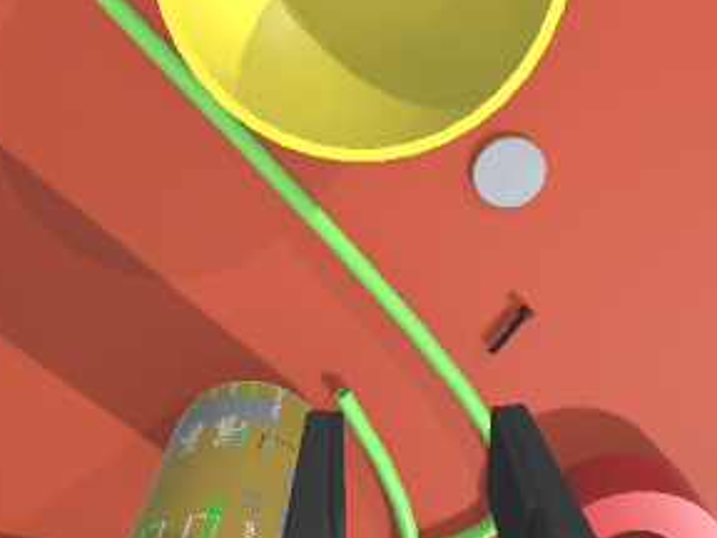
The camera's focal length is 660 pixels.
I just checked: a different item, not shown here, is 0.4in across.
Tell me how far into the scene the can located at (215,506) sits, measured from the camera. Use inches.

The depth is 6.8in.

